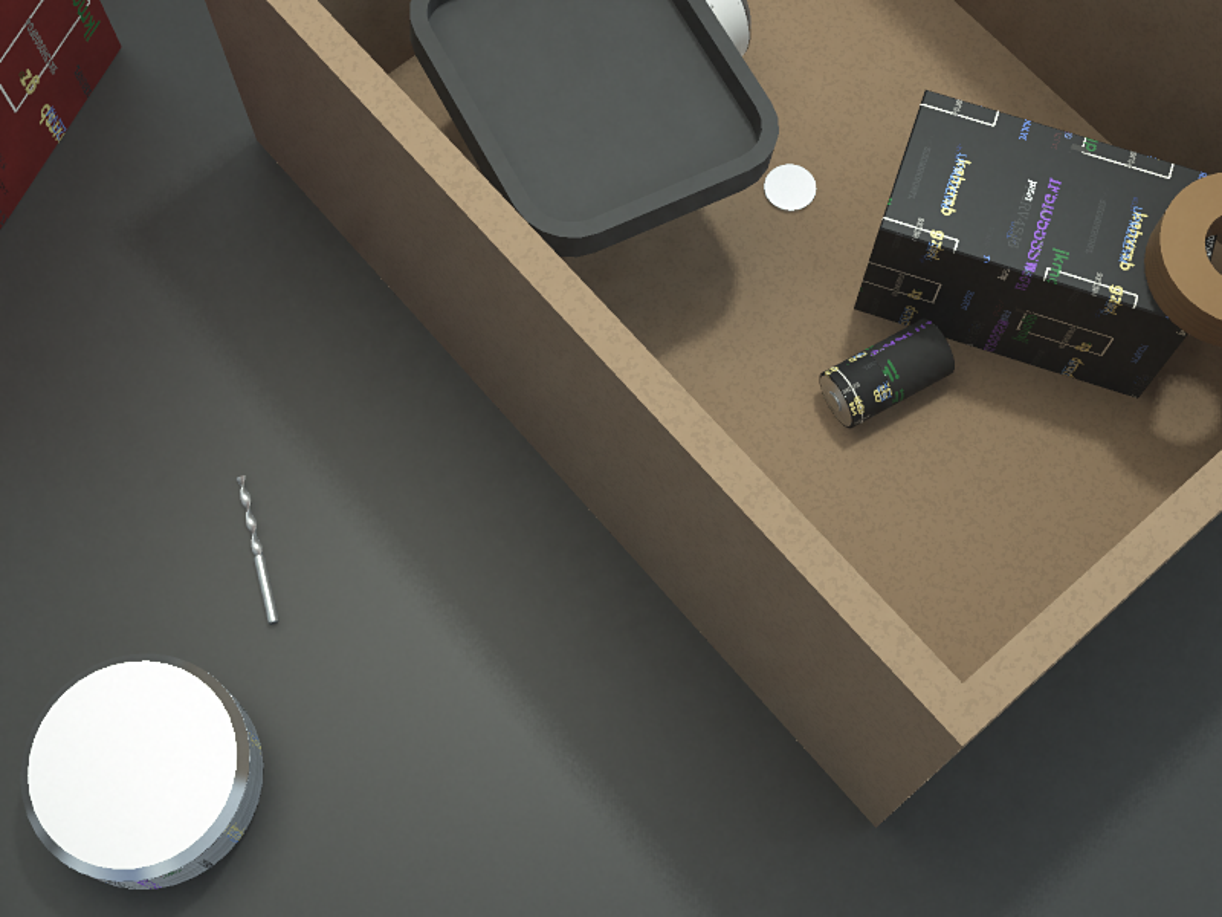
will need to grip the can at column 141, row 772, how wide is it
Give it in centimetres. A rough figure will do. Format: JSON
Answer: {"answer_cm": 8}
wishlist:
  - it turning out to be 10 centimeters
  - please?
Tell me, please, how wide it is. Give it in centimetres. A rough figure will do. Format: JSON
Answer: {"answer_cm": 8}
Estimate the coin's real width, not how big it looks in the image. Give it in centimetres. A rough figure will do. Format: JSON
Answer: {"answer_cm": 2}
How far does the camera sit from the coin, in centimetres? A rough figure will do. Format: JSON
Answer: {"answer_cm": 75}
